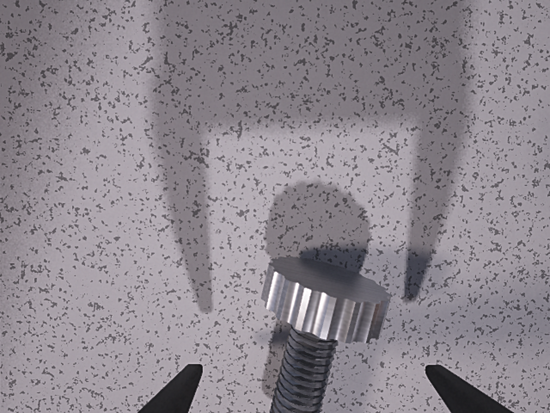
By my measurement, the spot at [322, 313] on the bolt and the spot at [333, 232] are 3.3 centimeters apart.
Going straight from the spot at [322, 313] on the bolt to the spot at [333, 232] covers 3.3 centimeters.
